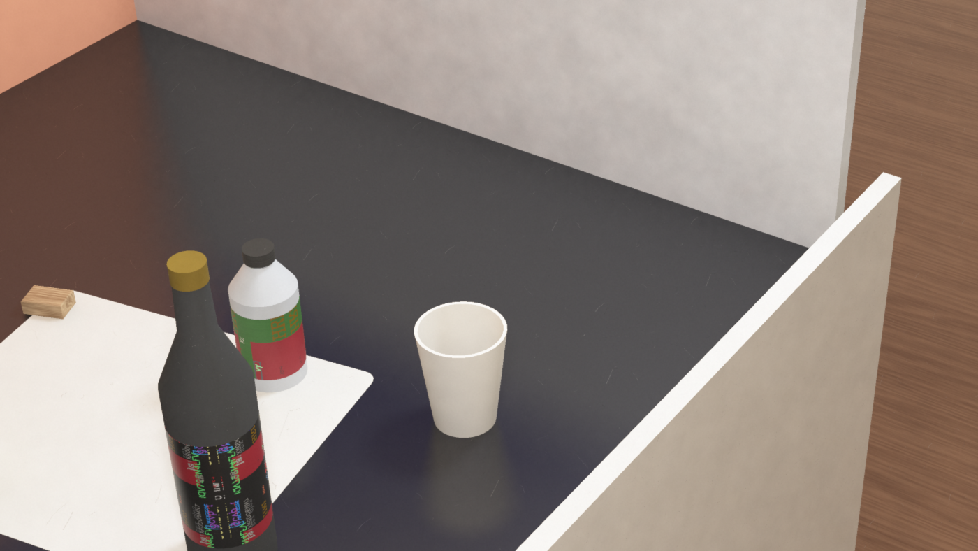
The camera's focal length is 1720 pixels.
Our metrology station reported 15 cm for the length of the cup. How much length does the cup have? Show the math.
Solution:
True span = 15.0 cm, as given
Answer: 15.0 cm
